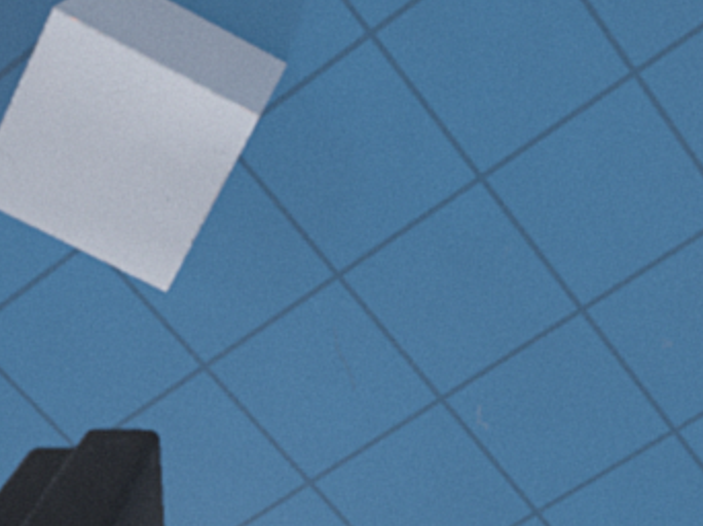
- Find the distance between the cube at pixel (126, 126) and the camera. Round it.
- About 6 inches.
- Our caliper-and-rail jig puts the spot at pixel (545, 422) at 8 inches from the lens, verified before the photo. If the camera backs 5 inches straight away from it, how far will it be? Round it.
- 13 inches.
